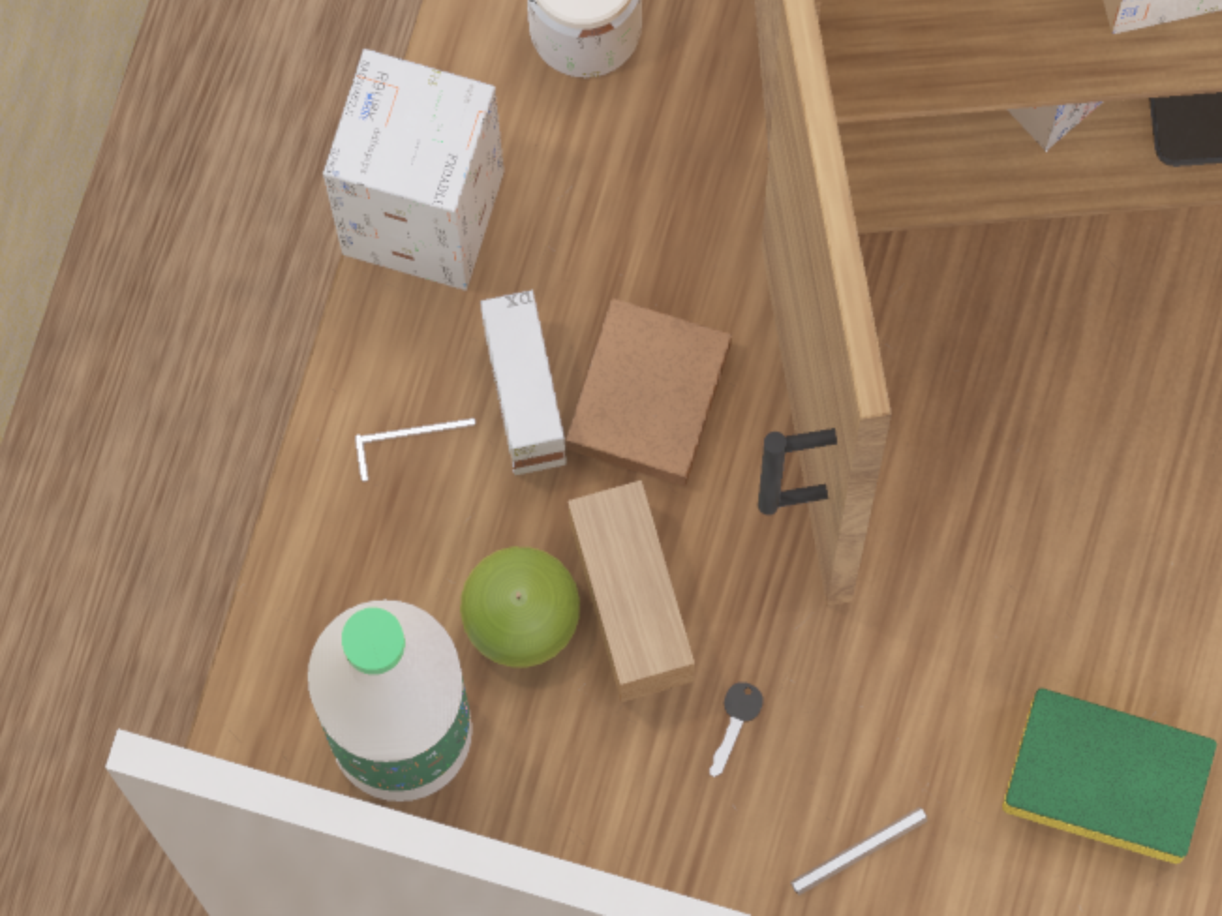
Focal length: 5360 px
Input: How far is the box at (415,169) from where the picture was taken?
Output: 2.76 m.
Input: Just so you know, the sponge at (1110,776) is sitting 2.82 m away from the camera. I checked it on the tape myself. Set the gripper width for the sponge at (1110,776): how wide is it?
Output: 0.07 m.
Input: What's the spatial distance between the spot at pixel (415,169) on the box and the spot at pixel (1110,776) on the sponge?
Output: 0.49 m.
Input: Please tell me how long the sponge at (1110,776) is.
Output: 0.1 m.
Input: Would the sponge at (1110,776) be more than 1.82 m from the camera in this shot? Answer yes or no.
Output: Yes.
